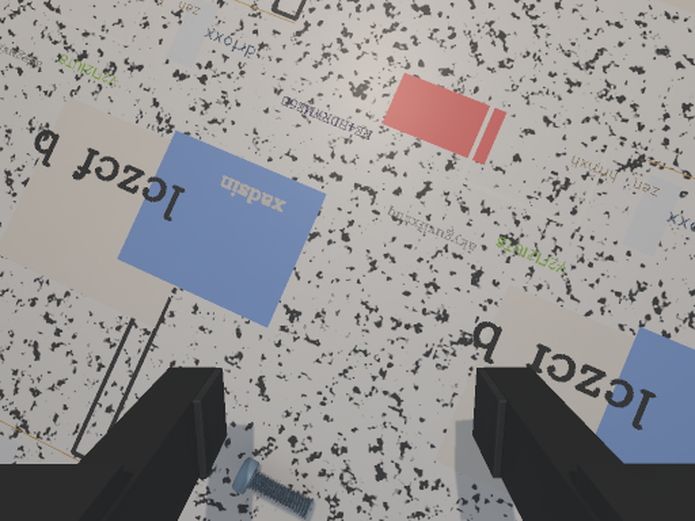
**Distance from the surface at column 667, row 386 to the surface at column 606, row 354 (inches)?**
roughly 1 inch

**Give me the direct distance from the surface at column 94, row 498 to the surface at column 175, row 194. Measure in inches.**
roughly 5 inches

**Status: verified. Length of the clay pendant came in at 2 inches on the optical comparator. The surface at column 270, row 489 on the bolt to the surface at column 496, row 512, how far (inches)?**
roughly 3 inches

